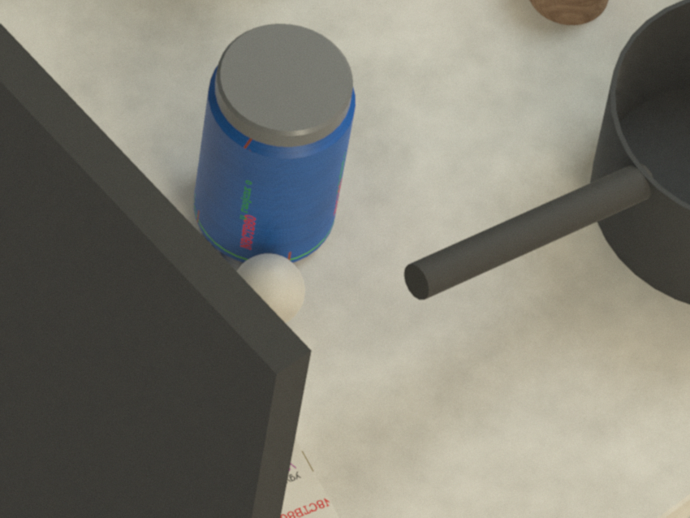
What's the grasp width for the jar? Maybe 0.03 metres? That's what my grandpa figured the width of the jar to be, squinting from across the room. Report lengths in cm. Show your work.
Distance from the camera ≈ 249.8 cm
Edge pixels: (202, 134), (346, 154)
Span in pixels = √((346 − 202)² + (154 − 134)²) = 145 px
Focal length ≈ 4370 px
Physical span = distance from the camera × span in pixels ÷ focal length = 249.8 × 145 ÷ 4370 = 8.3 cm
